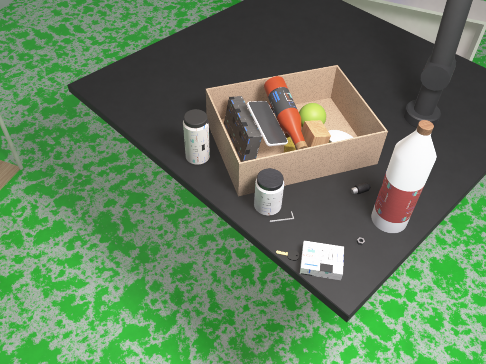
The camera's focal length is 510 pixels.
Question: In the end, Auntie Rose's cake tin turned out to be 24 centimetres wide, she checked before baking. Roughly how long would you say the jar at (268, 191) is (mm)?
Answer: 118 millimeters

